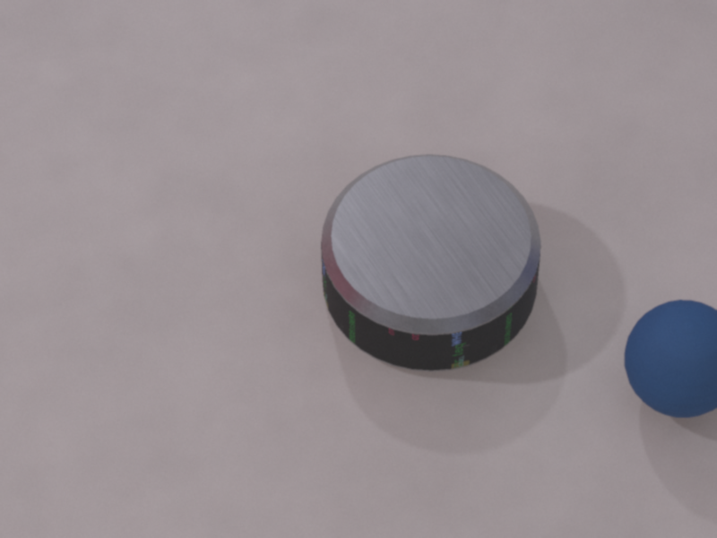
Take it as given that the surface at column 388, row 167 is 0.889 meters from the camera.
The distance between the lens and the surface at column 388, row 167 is 0.889 meters.
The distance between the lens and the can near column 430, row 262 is 0.864 meters.
